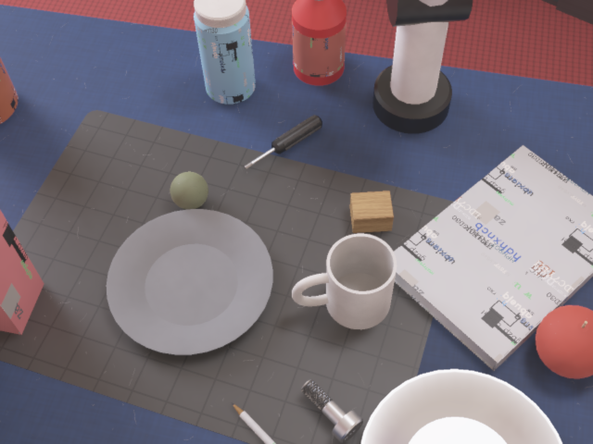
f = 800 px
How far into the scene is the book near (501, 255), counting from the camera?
84.2 cm.
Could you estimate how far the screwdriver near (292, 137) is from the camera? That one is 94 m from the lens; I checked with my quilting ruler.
Roughly 94 cm. The 94 m figure must have the wrong number or unit.
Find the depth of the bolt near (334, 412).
75 cm.
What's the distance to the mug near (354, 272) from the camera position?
85.2 cm.
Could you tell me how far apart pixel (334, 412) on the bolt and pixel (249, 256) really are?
19.8 cm.
